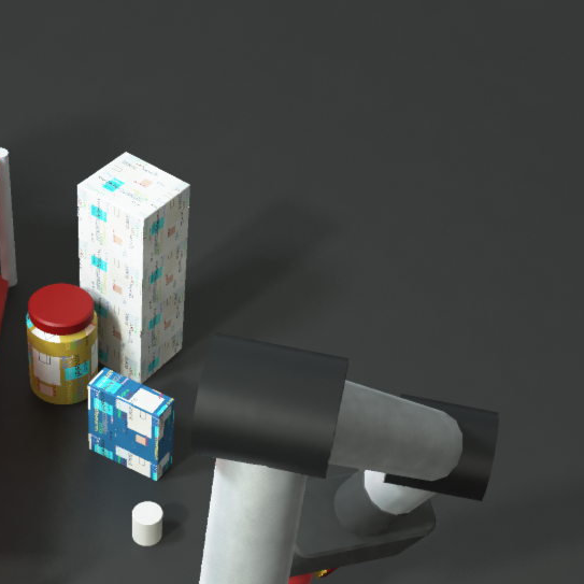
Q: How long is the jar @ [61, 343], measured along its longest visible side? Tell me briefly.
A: About 11.9 centimeters, I think.
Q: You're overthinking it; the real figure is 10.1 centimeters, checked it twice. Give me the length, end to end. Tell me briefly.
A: 10.1 centimeters.
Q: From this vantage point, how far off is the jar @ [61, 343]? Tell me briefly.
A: The depth is 102.8 centimeters.
